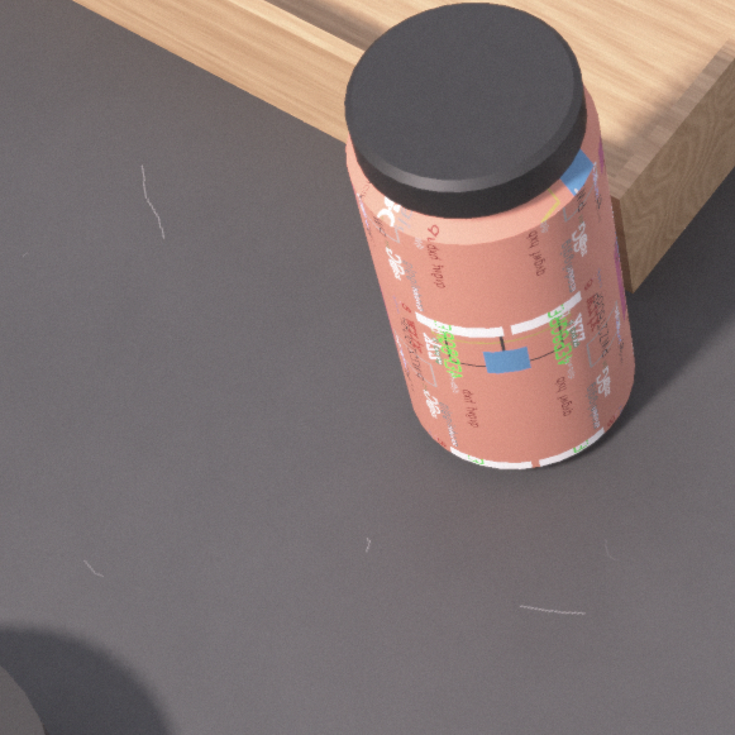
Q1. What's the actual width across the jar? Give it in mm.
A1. 61

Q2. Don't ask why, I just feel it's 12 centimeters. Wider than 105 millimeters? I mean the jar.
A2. no

